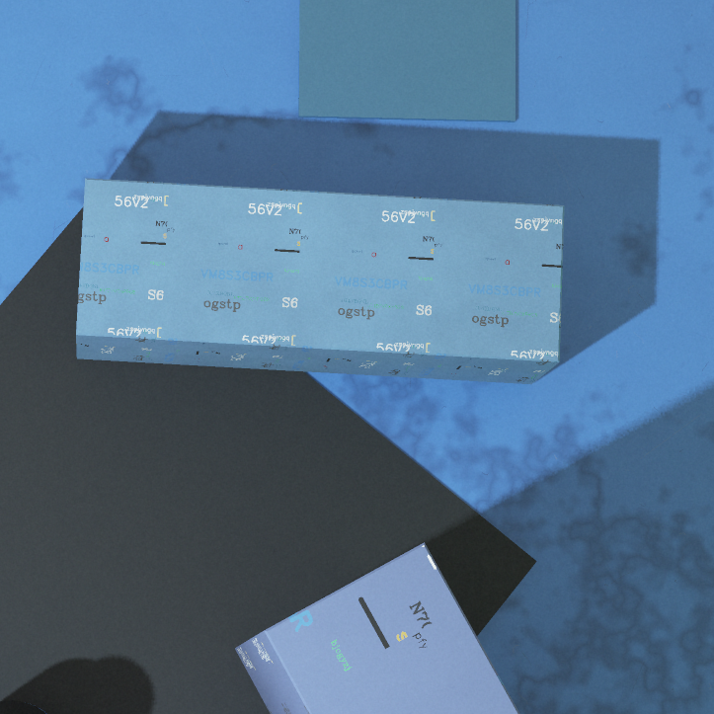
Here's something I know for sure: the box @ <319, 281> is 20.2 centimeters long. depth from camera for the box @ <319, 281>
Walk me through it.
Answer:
Real span ≈ 20.2 cm (your figure)
Edges: (80, 268), (560, 295)
Span in pixels = sqrt((560 - 80)^2 + (295 - 268)^2) = 481 px
Focal length ≈ 2750 px
Distance = focal length * real span / span in pixels = 2750 * 20.2 / 481 = 115.5 cm
